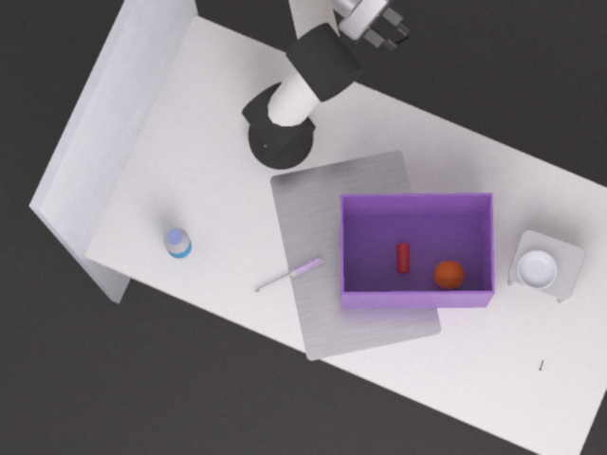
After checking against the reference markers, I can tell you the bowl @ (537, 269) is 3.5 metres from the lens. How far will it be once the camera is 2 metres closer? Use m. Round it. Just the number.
1.5
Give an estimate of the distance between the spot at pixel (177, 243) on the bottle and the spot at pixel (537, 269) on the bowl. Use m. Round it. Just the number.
0.6
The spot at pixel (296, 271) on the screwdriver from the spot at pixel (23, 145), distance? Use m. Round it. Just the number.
1
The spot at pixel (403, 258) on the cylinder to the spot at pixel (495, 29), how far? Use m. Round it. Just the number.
0.9
